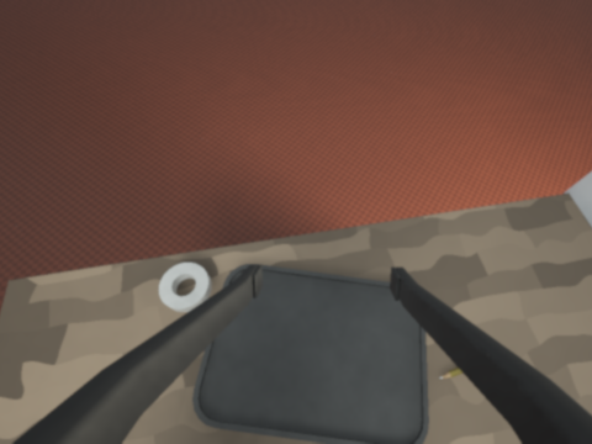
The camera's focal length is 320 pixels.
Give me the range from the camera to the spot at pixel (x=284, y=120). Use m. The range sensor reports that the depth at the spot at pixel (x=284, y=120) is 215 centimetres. The depth is 2.15 metres.
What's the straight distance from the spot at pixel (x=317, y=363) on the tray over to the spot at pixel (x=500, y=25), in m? It comes to 3.451 metres.
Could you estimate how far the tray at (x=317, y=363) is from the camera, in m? 0.57 metres from the camera.
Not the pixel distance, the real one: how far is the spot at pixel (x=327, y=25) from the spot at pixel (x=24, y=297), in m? 2.837 metres
